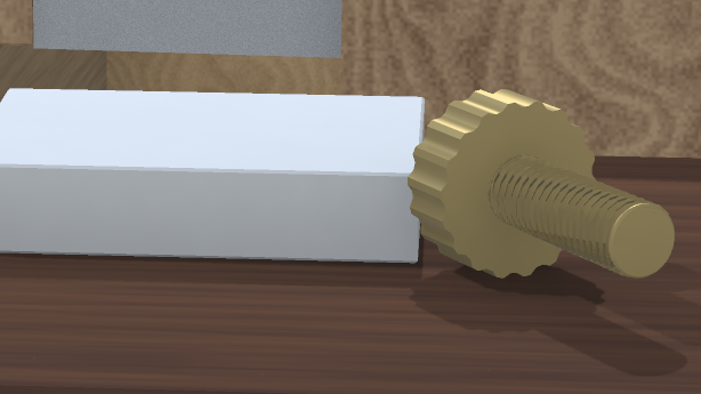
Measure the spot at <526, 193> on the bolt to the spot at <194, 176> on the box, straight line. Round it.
0.09 m.

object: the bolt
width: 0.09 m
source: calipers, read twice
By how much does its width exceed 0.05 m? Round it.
0.04 m.

